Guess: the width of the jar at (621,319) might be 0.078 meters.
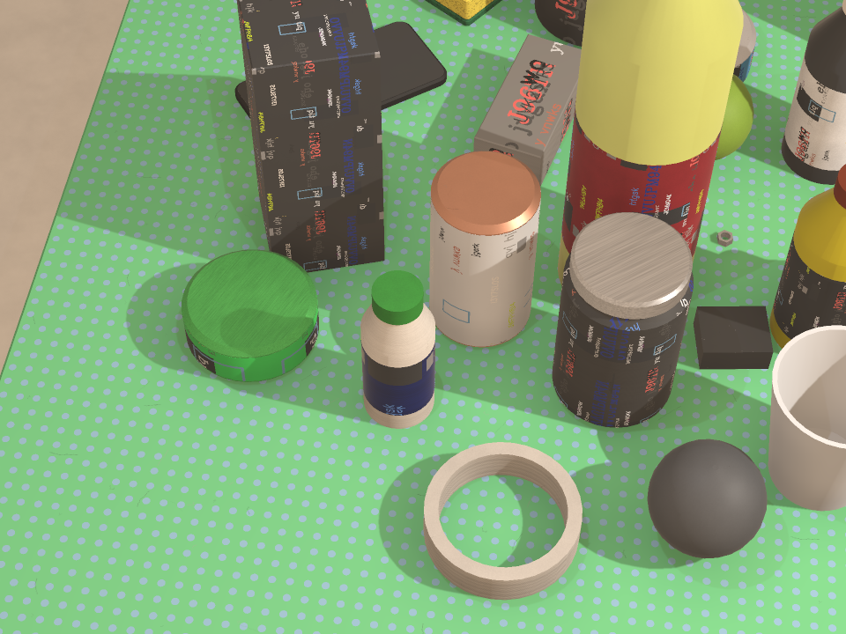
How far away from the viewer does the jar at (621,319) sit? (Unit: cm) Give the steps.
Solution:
Actual span: about 7.3 cm
Opposite edges: (559, 307), (683, 332)
Apparent span = sqrt((683 - 559)^2 + (332 - 307)^2) = 126 px
Focal length: about 1700 px
Depth = focal length * actual span / apparent span = 1700 * 7.3 / 126 = 98.5 cm
